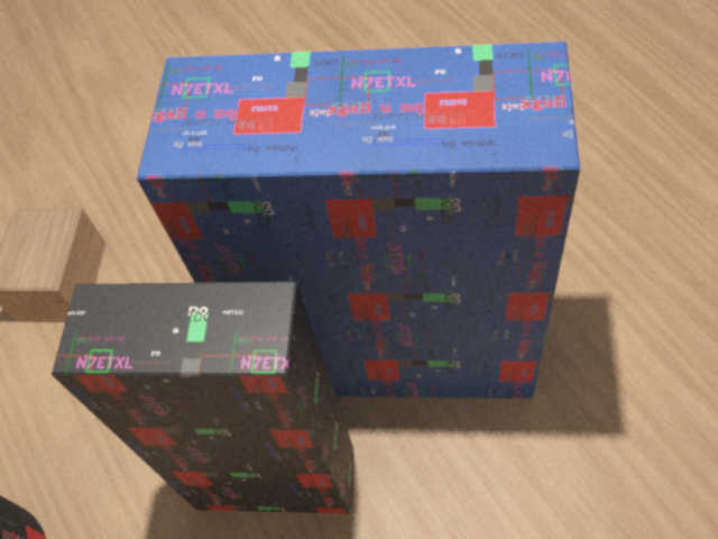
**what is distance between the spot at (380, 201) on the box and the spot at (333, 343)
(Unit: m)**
Approx. 0.122 m.

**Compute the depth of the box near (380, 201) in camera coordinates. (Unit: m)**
Approx. 0.289 m.

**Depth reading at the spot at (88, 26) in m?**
Approx. 0.641 m.

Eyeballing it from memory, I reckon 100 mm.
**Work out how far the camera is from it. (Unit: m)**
Approx. 0.641 m.

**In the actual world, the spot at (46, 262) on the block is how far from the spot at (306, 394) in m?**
Approx. 0.244 m.

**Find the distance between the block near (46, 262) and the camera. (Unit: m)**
Approx. 0.473 m.

